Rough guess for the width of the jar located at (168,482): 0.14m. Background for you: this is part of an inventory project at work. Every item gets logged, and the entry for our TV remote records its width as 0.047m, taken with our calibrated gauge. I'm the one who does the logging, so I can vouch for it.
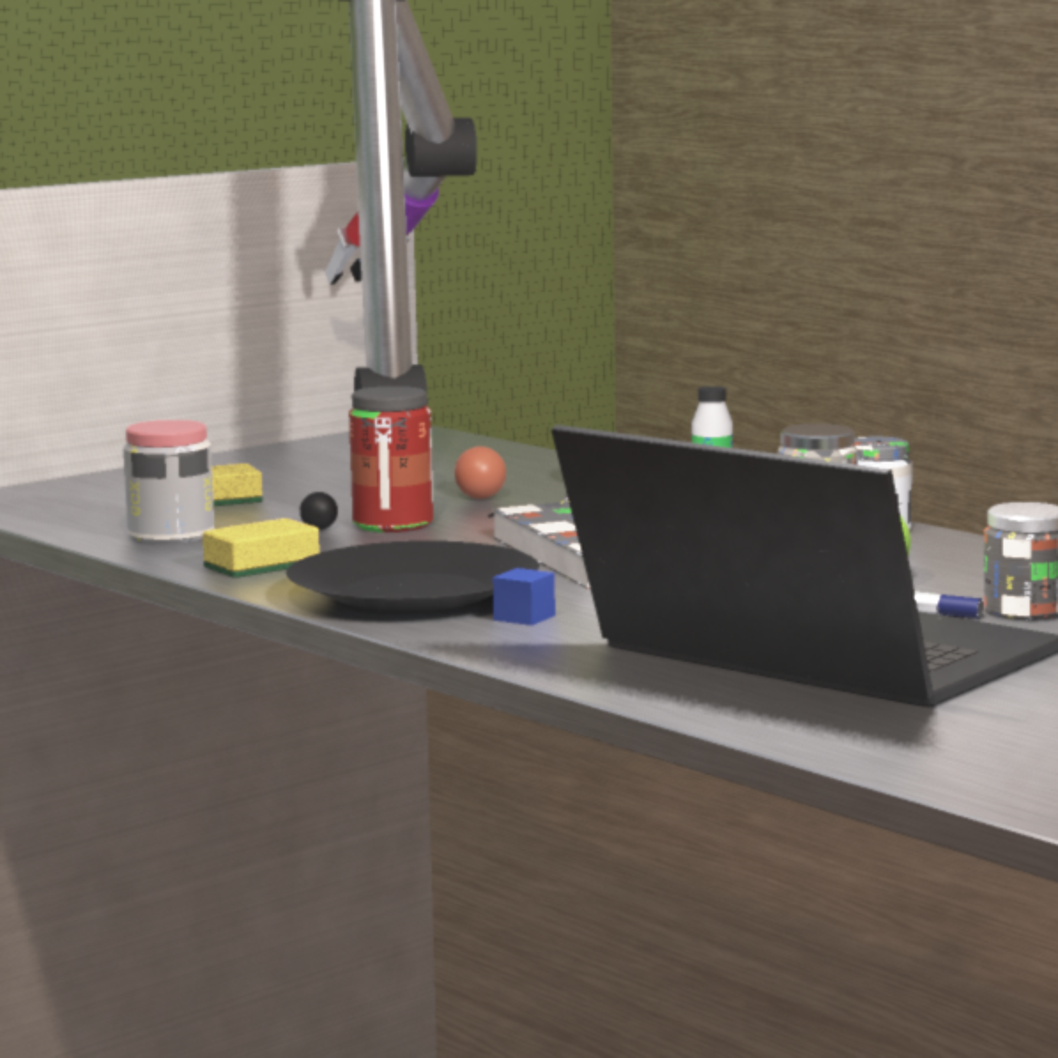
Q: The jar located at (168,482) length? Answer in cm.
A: Somewhere around 12 centimeters.
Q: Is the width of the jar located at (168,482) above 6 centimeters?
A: Yep
